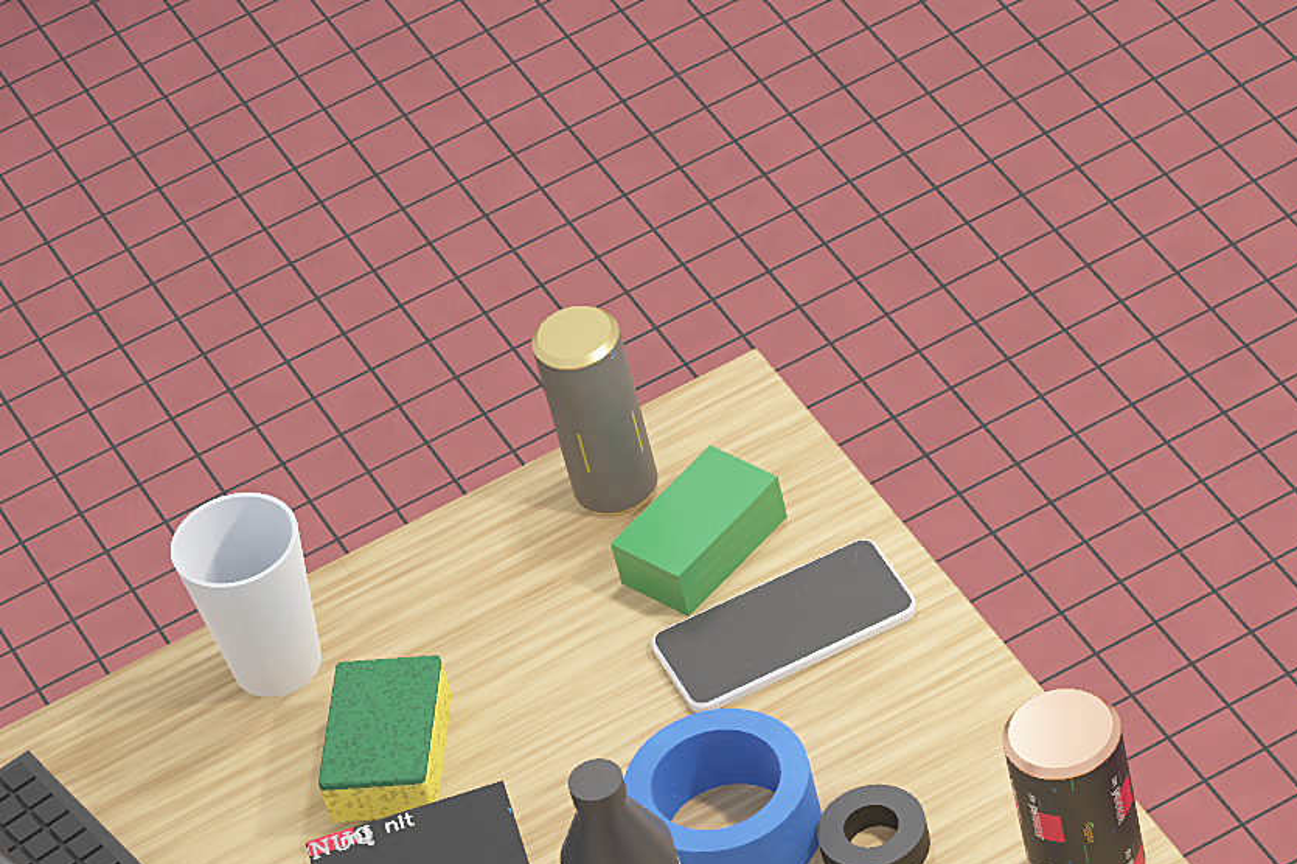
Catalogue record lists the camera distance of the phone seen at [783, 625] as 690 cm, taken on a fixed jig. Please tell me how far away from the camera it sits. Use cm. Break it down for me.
Depth = 690.0 cm (from the question)
Answer: 690.0 cm
